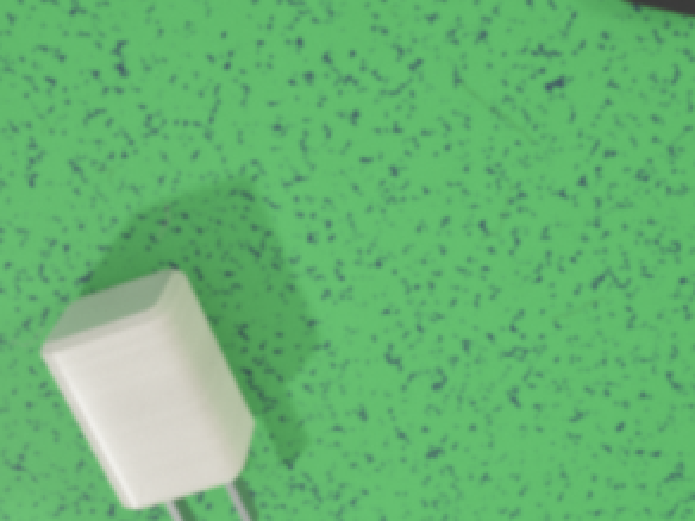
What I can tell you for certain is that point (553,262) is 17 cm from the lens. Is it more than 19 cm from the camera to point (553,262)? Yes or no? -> no
